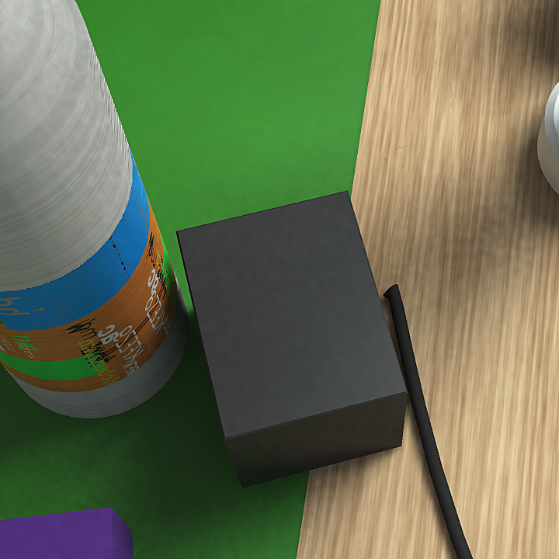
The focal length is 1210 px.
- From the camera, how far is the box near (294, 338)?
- 0.495 meters
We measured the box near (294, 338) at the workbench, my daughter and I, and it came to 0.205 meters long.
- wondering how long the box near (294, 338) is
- 0.205 meters
